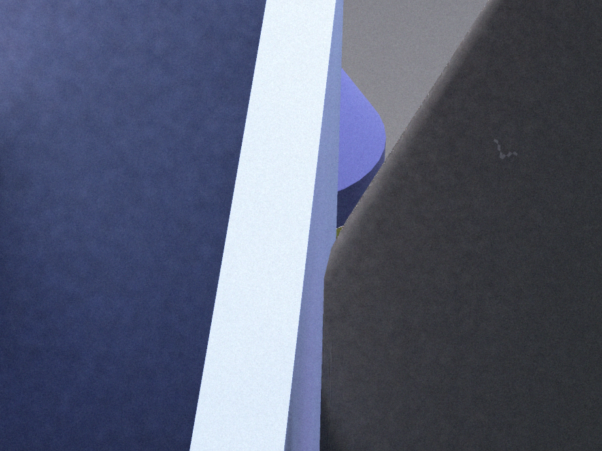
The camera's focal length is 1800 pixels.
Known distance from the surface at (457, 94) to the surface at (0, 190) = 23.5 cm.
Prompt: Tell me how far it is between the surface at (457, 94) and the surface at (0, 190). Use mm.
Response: 235 millimeters.

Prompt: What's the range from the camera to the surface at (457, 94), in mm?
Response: Roughly 267 millimeters.

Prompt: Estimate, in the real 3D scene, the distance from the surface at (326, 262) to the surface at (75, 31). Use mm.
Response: Roughly 84 millimeters.

